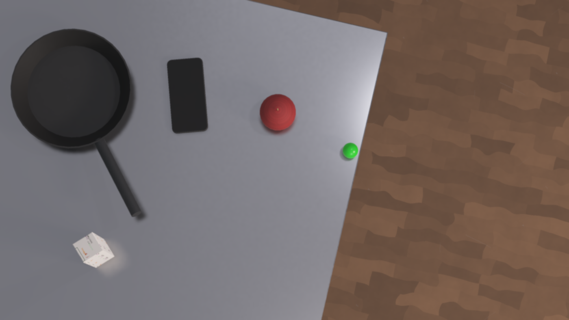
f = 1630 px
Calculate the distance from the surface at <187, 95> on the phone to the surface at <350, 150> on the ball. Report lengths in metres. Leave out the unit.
0.34
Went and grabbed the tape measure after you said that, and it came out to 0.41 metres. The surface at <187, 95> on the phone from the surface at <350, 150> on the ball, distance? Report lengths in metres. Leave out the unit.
0.41
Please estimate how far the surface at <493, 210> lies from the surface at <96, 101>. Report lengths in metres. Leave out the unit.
1.33
